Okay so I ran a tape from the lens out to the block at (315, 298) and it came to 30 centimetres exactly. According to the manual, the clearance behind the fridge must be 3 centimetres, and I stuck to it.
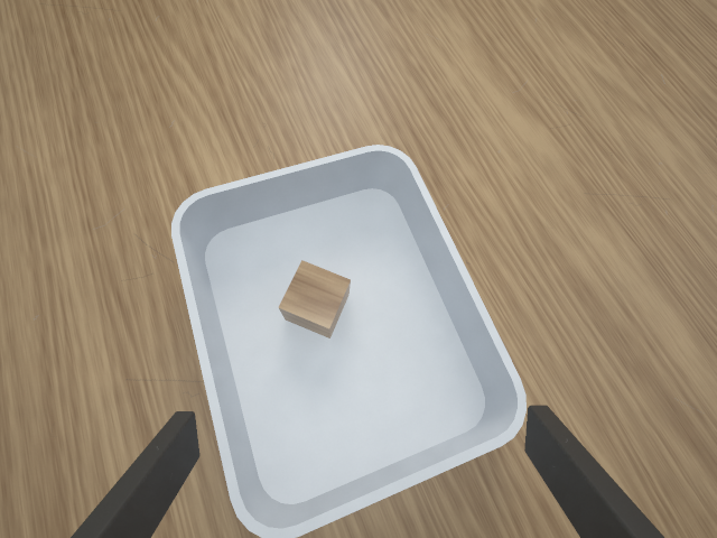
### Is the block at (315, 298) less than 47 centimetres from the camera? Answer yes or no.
Yes.

